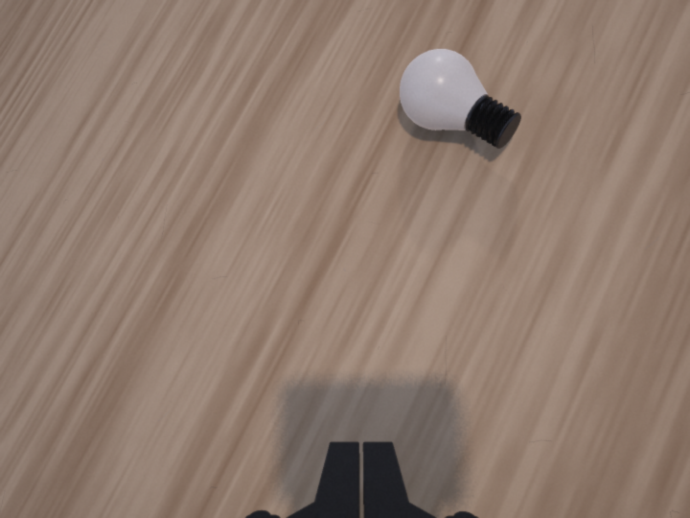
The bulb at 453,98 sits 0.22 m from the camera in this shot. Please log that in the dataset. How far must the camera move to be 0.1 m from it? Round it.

0.12 m

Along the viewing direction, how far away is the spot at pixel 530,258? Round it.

around 0.22 m

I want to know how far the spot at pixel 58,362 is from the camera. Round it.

around 0.27 m

